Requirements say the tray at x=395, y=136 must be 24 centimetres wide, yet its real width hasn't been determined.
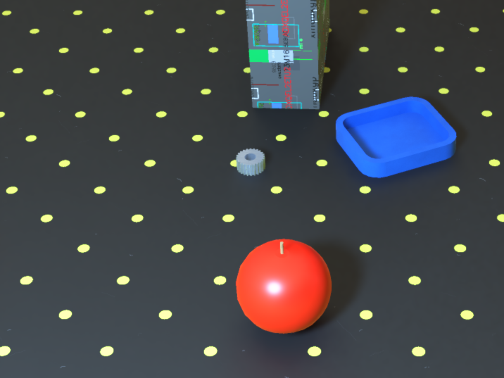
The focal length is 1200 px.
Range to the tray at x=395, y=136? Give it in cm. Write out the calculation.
Actual span ≈ 10.0 cm
Edges: (344, 150), (447, 123)
Span in pixels = √((447 - 344)² + (150 - 123)²) = 106 px
Distance from the camera = focal length · actual span / span in pixels = 1200 · 10.0 / 106 = 113.2 cm
